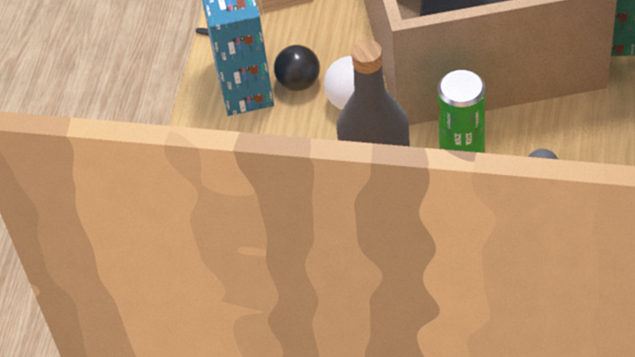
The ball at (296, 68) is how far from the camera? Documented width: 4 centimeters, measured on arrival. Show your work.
Actual span = 4.0 cm (as stated)
Edge pixels: (273, 67), (320, 67)
Span in pixels = 320 - 273 = 47 px
Focal length ≈ 1530 px
Depth = focal length · actual span / span in pixels = 1530 · 4.0 / 47 = 130.2 cm
